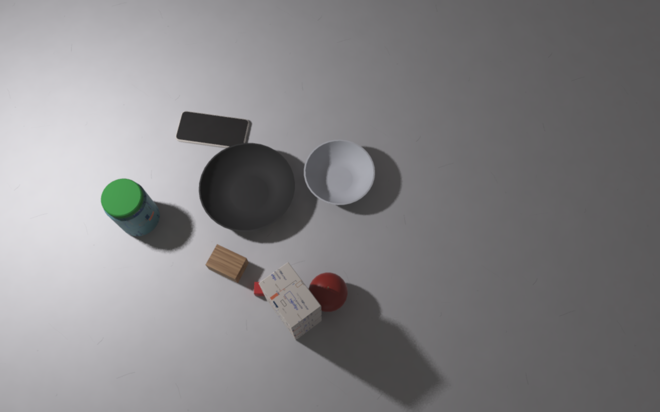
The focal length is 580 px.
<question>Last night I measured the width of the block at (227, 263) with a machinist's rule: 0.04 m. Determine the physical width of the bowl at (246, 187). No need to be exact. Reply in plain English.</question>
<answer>The bowl at (246, 187) measures 0.15 m across.</answer>
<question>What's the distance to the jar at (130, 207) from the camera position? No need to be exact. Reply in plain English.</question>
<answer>Measured from the camera, the jar at (130, 207) is 0.86 m away.</answer>
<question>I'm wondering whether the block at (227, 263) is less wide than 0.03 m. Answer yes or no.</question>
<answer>No.</answer>
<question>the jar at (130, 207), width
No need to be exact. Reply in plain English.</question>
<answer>Measured across, the jar at (130, 207) comes to 0.06 m.</answer>
